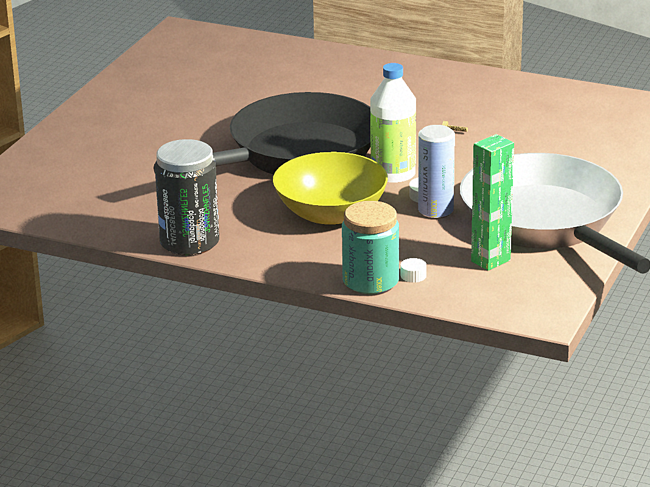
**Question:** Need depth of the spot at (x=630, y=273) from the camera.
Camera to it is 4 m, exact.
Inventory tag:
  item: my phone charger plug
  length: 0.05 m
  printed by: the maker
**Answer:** 4 m.

